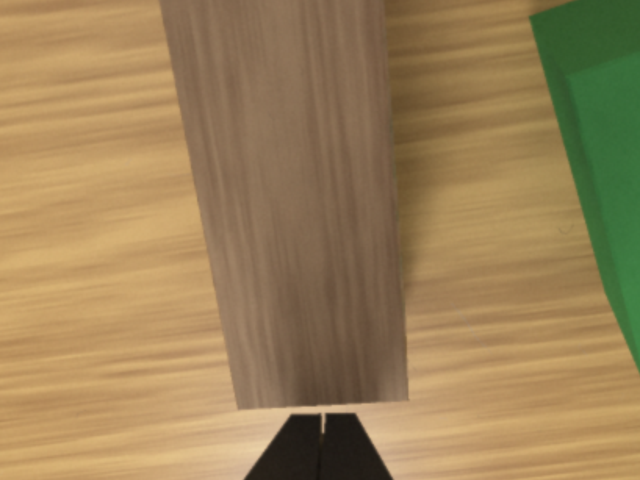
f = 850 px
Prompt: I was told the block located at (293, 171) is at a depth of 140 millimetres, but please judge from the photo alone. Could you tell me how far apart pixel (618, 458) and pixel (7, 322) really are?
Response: Approximately 164 millimetres.

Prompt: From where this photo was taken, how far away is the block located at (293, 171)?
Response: Approximately 154 millimetres.

